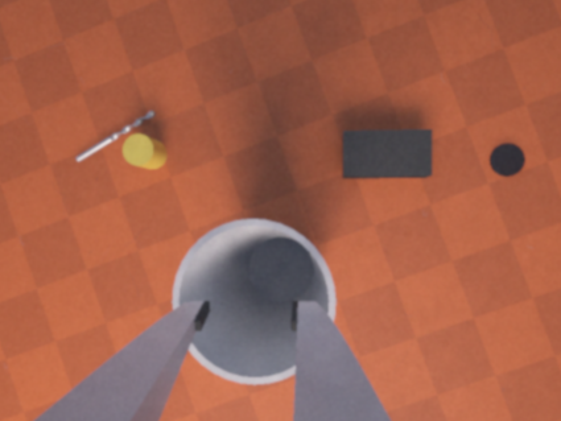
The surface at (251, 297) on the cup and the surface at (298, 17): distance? The 3D distance between the surface at (251, 297) on the cup and the surface at (298, 17) comes to 19.8 centimetres.
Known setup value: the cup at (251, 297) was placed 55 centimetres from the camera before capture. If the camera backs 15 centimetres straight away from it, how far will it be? Going by the figure you gave, it's 70 centimetres.
